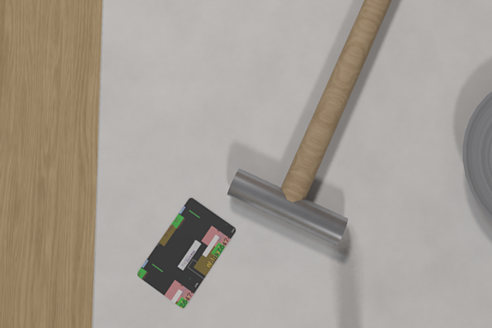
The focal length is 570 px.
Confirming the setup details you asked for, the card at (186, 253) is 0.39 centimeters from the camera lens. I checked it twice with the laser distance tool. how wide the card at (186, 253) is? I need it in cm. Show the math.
0.39 centimeters can't be right, so I'll go by the picture.
Depth ≈ 53.0 cm
Endpoints: (162, 236), (210, 269)
Span in pixels = sqrt((210 - 162)^2 + (269 - 236)^2) = 58 px
True span = depth * span in pixels / focal length = 53.0 * 58 / 570 = 5.4 cm
